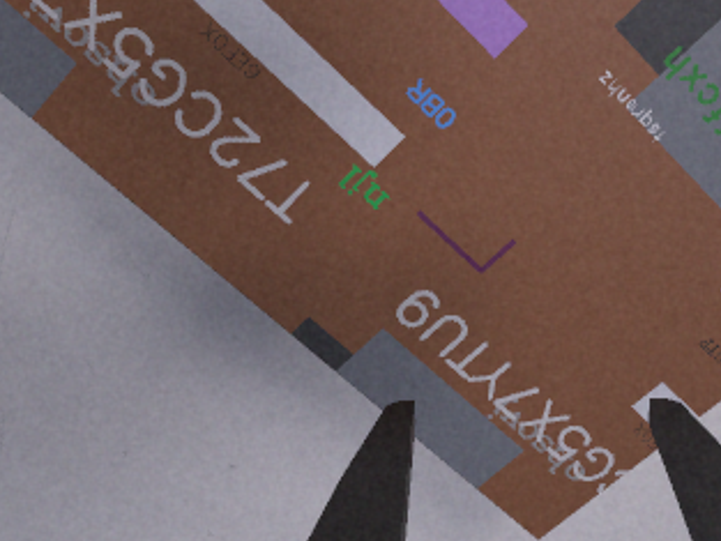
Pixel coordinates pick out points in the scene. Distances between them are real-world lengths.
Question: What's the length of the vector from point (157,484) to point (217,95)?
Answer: 17.6 centimeters

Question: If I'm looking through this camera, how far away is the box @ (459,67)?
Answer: 20.2 centimeters

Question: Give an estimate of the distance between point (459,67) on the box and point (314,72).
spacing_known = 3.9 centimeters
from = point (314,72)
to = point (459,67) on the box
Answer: 3.9 centimeters

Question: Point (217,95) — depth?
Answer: 21.2 centimeters

